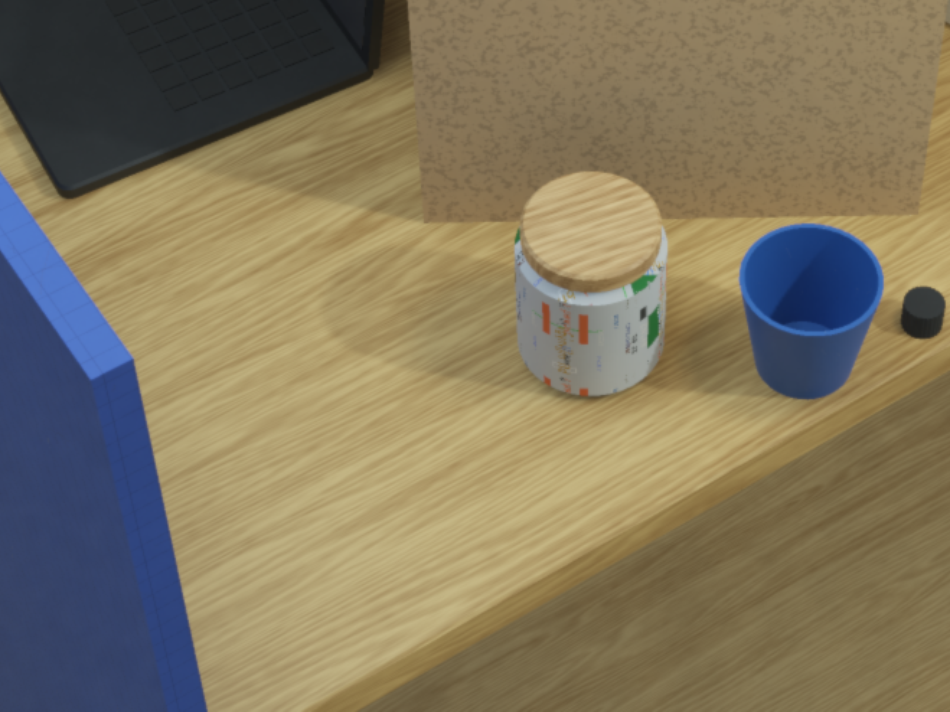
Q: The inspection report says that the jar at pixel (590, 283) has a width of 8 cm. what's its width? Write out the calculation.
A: Real span = 8.0 cm (given)
No estimate is needed, so the answer is 8.0 cm.
